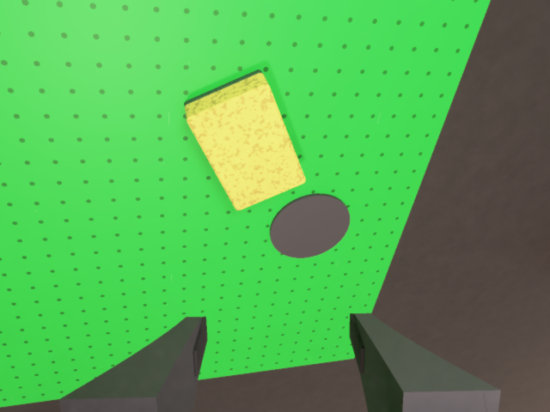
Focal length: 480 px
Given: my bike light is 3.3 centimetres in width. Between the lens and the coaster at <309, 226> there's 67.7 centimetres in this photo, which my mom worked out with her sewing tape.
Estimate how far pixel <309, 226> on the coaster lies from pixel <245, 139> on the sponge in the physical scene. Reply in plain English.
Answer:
Measured point to point, pixel <245, 139> on the sponge and pixel <309, 226> on the coaster are 20.2 centimetres apart.
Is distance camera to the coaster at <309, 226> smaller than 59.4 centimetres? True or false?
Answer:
false
